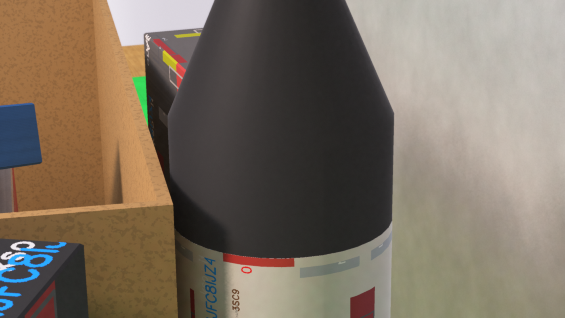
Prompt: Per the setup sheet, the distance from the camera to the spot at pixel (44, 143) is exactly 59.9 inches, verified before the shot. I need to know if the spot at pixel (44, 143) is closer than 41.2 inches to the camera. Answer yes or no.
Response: No

